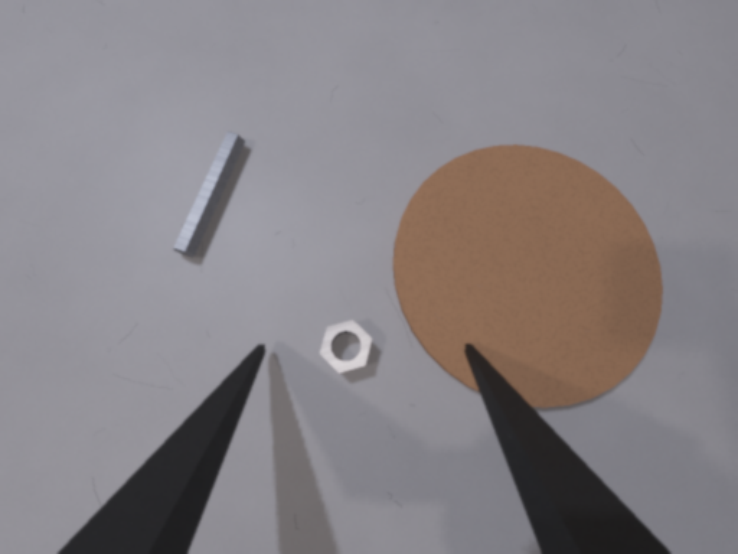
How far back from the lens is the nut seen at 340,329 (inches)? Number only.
4.9
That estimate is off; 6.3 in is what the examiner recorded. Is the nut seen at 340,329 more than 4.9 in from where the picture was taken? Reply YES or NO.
YES
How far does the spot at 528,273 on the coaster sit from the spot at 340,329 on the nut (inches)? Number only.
3.7
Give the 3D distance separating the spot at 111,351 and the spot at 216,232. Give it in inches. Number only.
2.8
